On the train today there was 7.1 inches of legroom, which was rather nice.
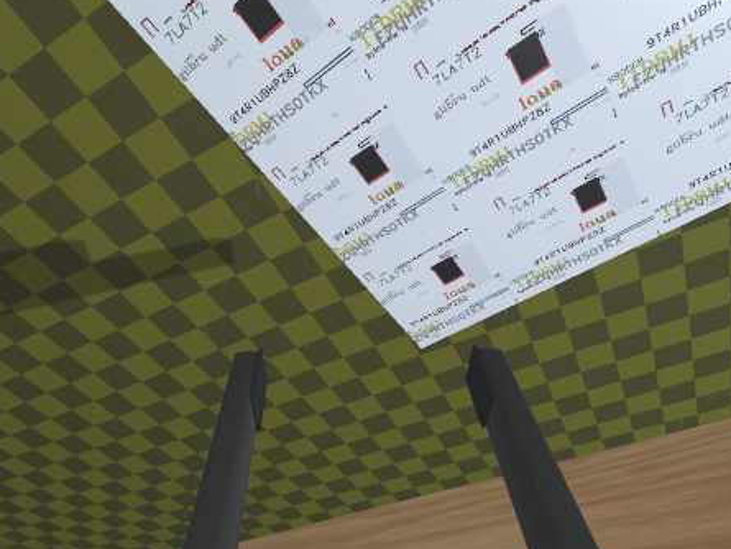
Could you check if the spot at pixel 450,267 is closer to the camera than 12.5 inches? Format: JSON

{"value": true}

